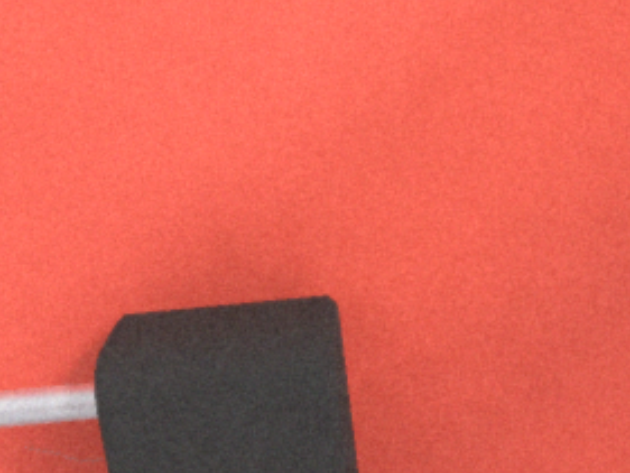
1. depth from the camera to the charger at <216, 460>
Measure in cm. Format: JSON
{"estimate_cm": 12.7}
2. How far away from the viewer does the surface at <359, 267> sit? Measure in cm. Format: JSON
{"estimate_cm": 14}
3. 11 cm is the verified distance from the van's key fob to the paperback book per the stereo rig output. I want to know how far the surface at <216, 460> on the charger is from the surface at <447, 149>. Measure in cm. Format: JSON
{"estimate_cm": 4.6}
